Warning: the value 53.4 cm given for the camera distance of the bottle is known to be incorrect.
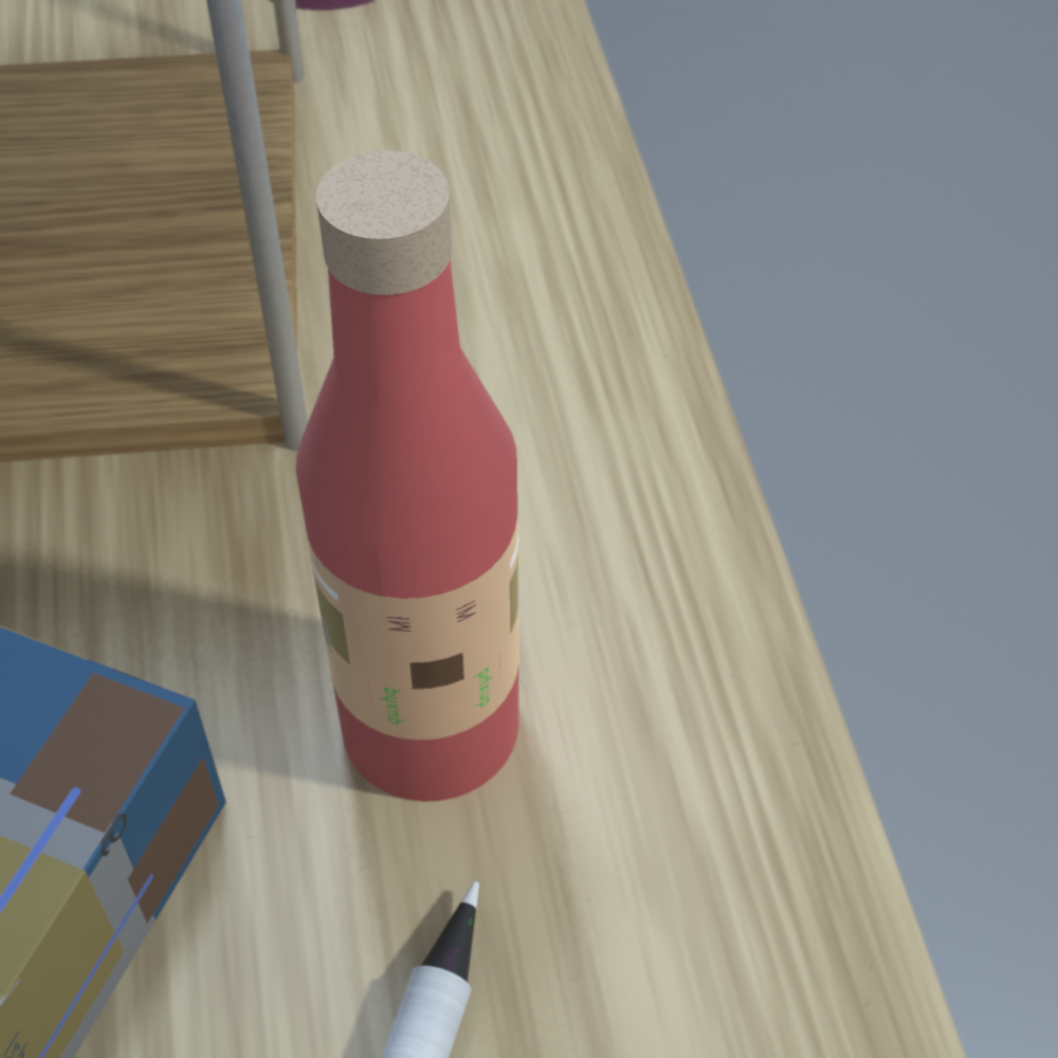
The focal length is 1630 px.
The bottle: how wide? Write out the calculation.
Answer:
Distance ≈ 43.3 cm
Endpoints: (299, 494), (516, 457)
Apparent size = √((516 - 299)² + (494 - 457)²) = 220 px
True size = distance × apparent size / focal length = 43.3 × 220 / 1630 = 5.8 cm
